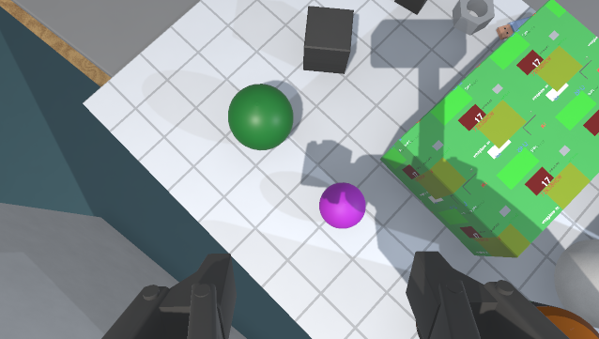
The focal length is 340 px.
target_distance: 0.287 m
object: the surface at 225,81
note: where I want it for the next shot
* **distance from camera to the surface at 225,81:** 0.336 m
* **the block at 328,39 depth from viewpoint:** 0.301 m
